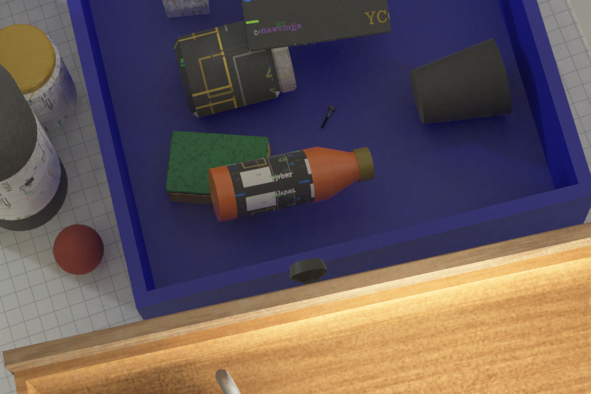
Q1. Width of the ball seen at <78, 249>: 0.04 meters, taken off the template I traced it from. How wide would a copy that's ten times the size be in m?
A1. It works out to 0.4 meters.

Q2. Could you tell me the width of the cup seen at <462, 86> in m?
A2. 0.05 meters

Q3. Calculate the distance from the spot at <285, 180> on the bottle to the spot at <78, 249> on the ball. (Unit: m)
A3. 0.17 meters

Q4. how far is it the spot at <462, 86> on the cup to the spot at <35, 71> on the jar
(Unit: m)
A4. It comes to 0.33 meters.

